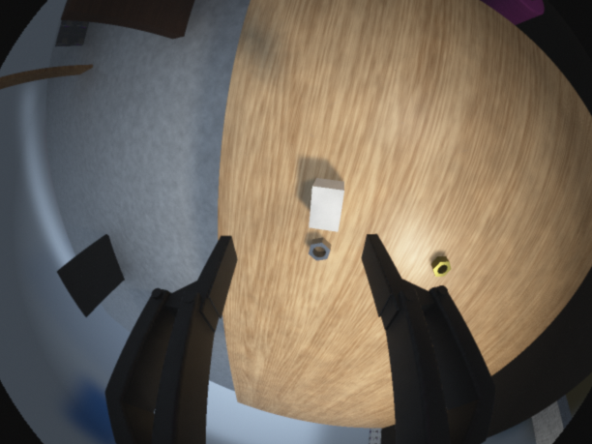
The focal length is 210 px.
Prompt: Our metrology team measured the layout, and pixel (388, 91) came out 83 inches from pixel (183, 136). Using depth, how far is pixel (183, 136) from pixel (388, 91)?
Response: Using the given value, 83 inches.

